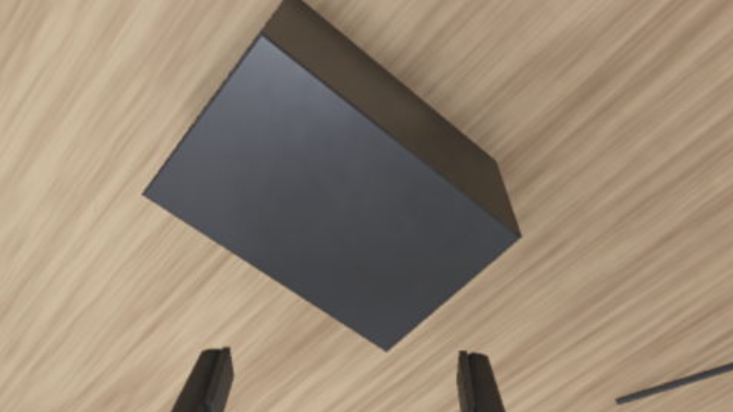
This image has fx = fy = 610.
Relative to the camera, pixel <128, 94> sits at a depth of 23 centimetres.
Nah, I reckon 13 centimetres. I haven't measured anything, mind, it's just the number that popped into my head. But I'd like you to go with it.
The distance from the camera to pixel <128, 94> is 23 centimetres.
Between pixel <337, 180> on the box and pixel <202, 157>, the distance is 4.1 centimetres.
